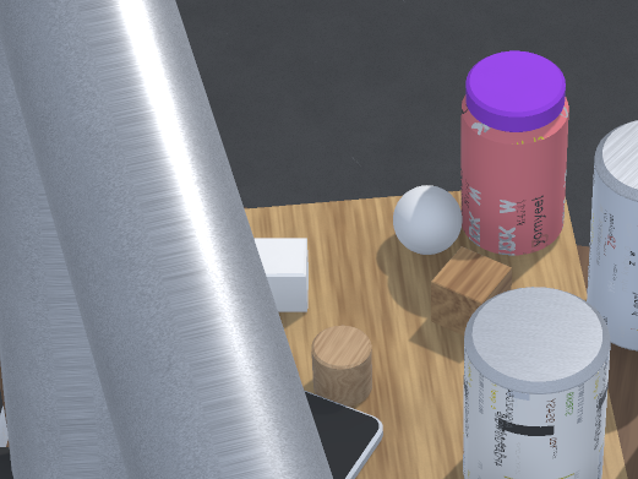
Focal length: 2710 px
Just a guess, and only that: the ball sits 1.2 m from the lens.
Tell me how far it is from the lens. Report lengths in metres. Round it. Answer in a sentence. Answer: The camera sees the ball at a depth of 1.5 m.
